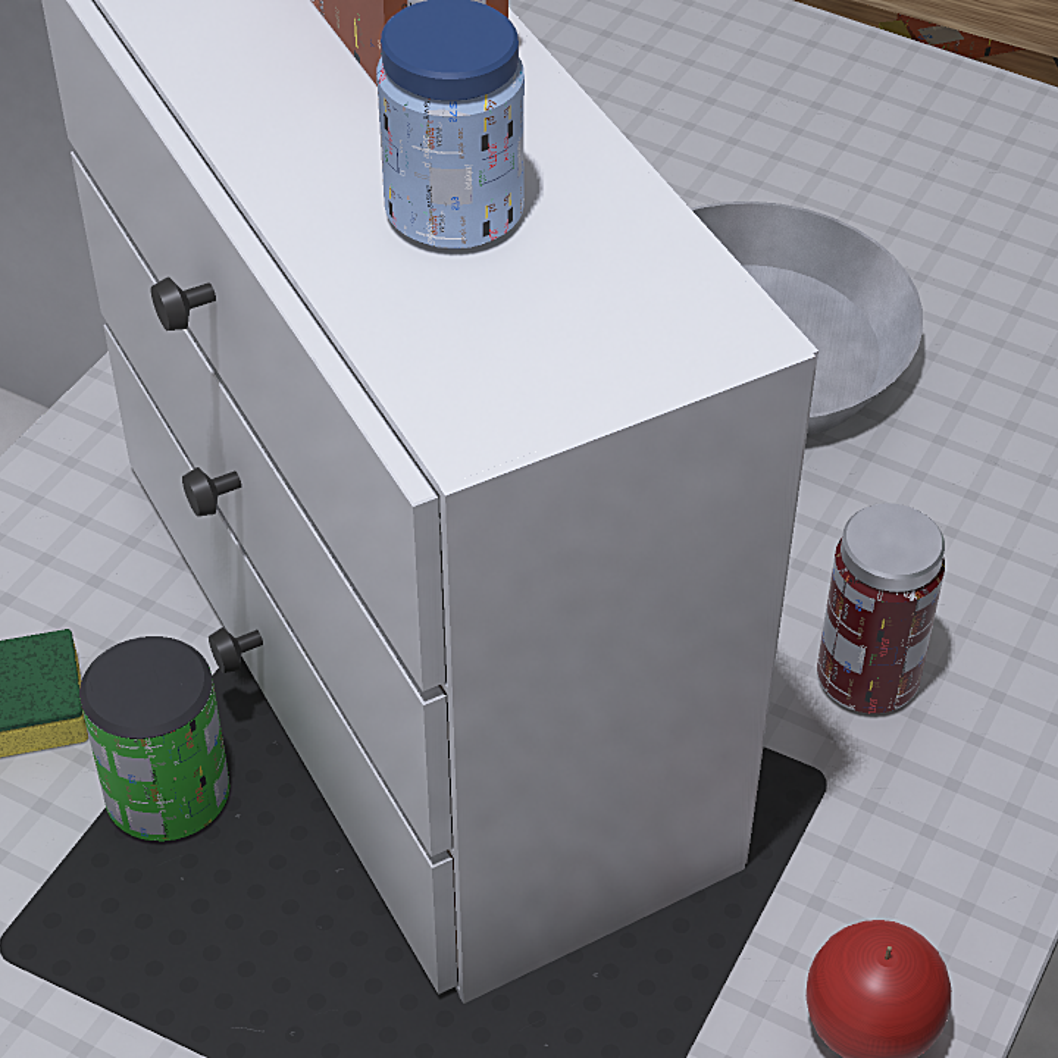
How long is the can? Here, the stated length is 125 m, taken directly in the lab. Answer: About 125 millimetres, going by the photo. Is 125 m a typo?
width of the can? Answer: 72 millimetres
